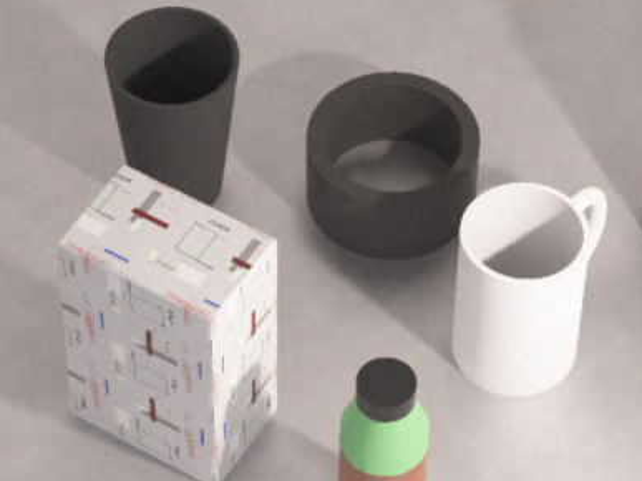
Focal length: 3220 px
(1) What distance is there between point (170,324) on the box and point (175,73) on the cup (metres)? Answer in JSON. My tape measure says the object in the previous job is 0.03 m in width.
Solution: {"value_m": 0.23}
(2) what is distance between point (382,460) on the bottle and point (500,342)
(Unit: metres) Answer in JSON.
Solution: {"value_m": 0.13}
